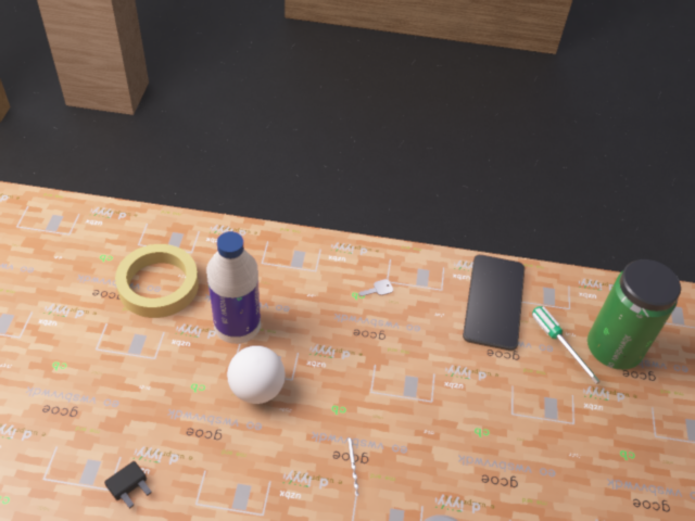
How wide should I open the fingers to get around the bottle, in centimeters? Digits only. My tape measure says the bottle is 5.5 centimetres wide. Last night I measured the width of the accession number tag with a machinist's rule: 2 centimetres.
5.5
